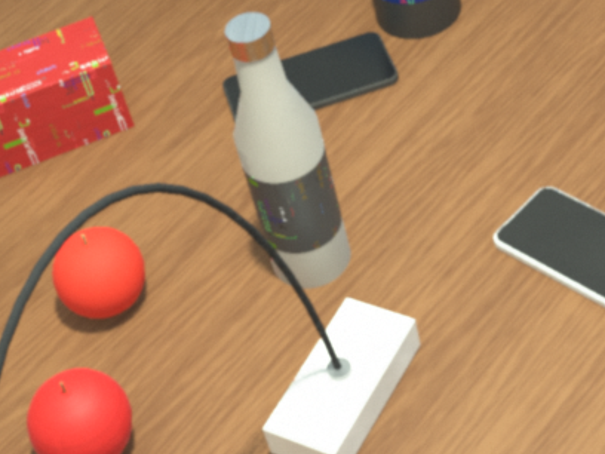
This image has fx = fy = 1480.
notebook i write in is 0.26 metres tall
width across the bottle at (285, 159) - 0.06 metres
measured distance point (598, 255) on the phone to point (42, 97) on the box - 0.47 metres
